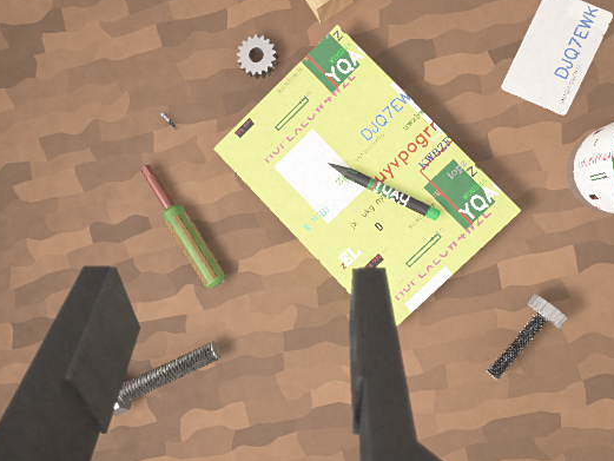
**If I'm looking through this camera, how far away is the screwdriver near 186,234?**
41.8 centimeters, roughly.

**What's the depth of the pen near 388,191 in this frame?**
The depth is 38.3 centimeters.

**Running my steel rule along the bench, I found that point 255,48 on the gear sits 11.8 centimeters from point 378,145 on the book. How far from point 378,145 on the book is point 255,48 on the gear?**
I get 11.8 centimeters.

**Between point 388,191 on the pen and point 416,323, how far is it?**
Straight line: 10.1 centimeters.

